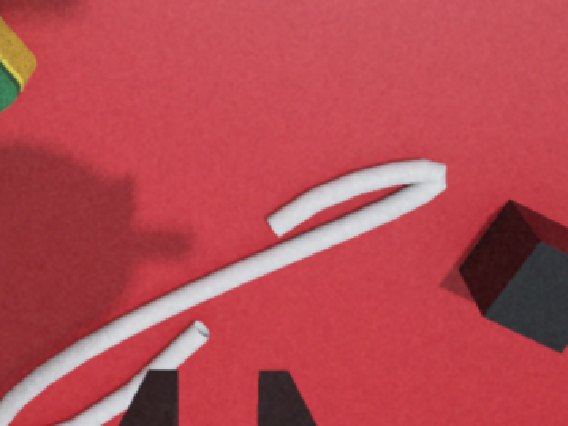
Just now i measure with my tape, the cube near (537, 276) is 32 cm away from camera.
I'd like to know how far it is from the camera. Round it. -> 32 cm
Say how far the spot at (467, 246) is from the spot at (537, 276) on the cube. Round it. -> ~4 cm
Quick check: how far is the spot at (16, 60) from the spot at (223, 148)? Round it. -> ~8 cm
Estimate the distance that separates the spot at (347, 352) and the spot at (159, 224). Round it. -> ~10 cm
